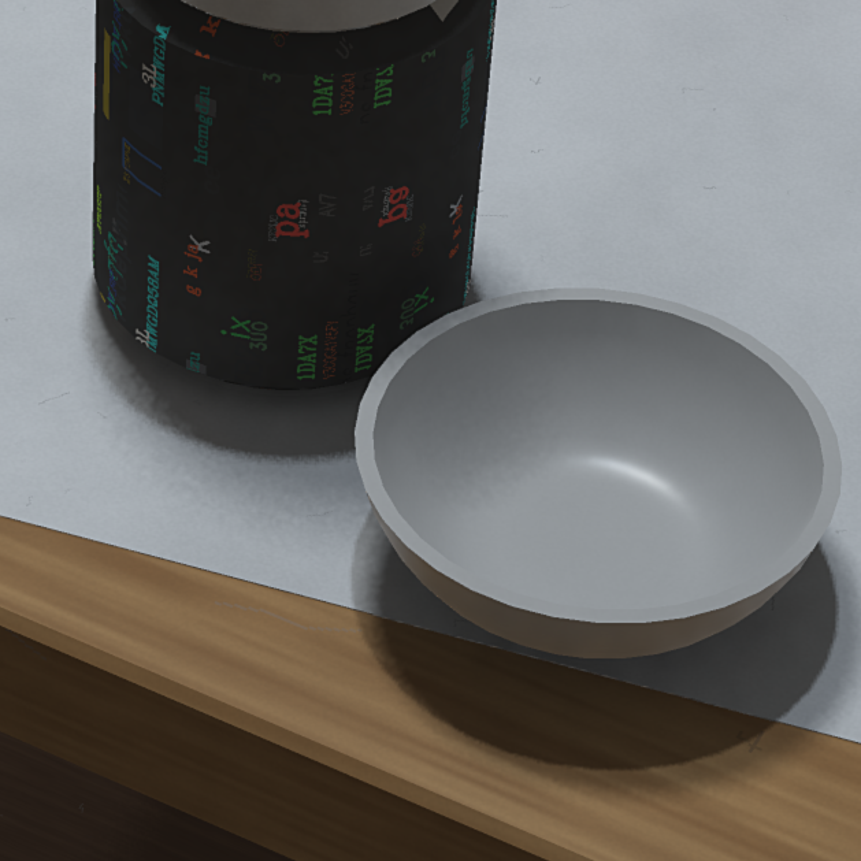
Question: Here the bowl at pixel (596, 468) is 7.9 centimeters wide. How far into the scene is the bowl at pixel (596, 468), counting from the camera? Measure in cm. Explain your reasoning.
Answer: True span ~ 7.9 cm (from the question)
Endpoints: (360, 472), (841, 472)
Apparent span = 841 - 360 = 481 px
Focal length ~ 4290 px
Depth = focal length * true span / apparent span = 4290 * 7.9 / 481 = 70.5 cm
